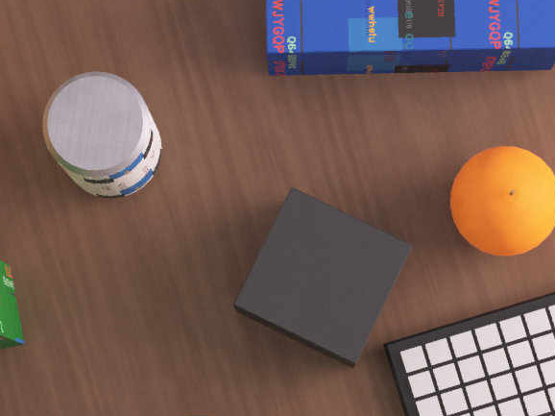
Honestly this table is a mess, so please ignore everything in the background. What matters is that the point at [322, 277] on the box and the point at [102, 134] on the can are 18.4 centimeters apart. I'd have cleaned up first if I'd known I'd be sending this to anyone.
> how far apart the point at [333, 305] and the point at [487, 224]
12.3 centimeters
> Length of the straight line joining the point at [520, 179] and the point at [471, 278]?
10 centimeters
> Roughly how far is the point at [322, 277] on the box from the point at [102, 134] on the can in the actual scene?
18.4 centimeters
